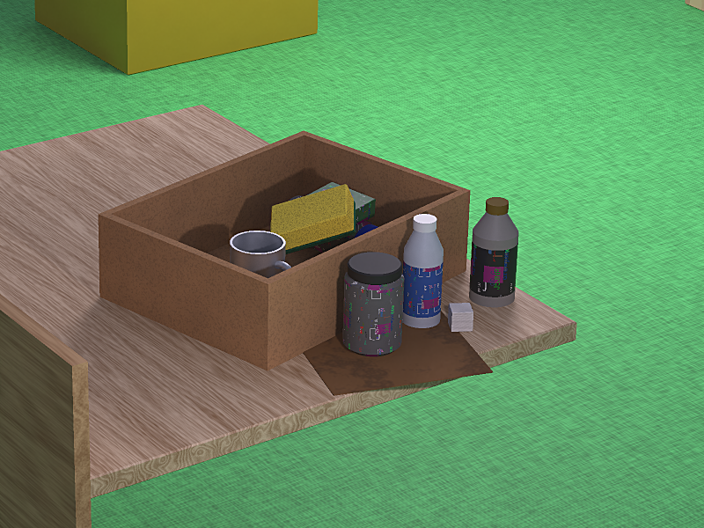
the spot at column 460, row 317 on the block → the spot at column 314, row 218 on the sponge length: 0.23 m
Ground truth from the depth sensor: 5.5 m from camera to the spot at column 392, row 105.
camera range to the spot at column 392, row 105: 5.5 m
